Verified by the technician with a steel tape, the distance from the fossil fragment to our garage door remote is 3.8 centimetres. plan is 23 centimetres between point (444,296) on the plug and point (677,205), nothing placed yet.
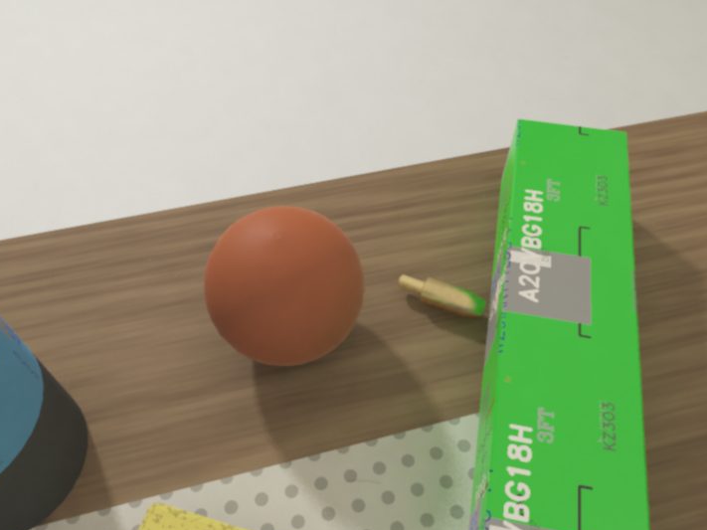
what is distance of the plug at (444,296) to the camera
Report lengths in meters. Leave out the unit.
0.249
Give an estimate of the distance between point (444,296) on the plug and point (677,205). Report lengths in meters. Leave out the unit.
0.124
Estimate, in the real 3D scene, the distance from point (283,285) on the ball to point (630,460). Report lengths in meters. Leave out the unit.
0.115
